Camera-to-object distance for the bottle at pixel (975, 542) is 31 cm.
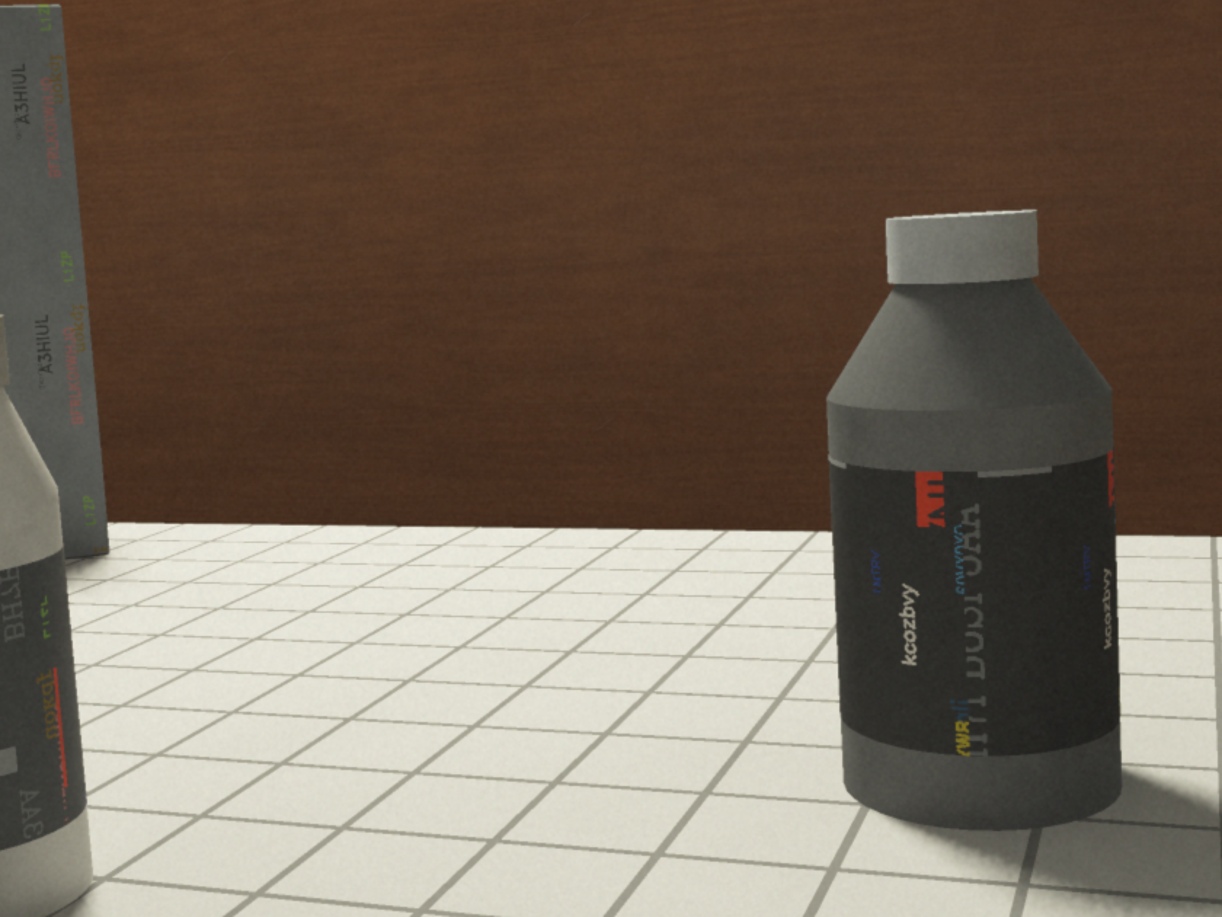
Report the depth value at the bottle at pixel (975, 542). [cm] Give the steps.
Depth = 31.0 cm (your figure)
So the depth is 31.0 cm.
